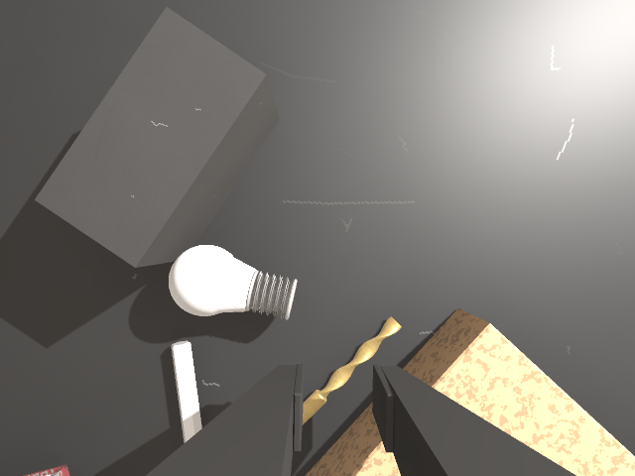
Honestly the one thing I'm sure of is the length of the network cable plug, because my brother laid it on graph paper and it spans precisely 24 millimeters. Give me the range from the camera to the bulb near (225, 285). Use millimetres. 152 millimeters
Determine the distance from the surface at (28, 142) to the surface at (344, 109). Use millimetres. 136 millimeters
